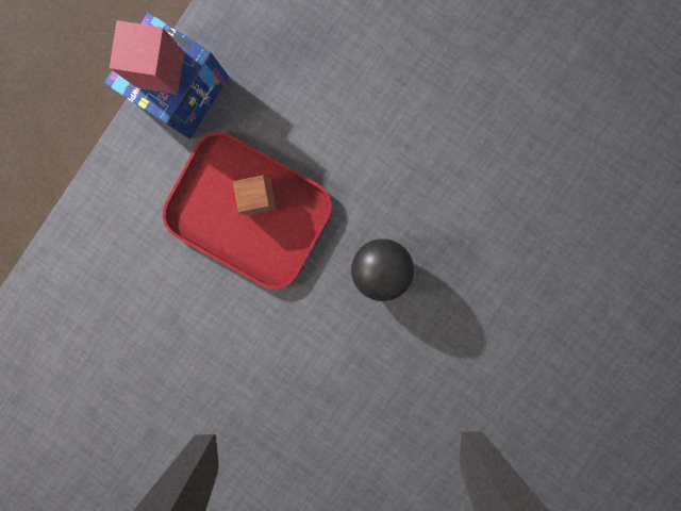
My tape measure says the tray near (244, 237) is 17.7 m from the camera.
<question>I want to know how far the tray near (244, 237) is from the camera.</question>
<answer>About 17.7 inches, going by the photo. Is 17.7 m a typo?</answer>
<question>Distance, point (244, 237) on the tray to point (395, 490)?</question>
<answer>around 13.4 inches</answer>
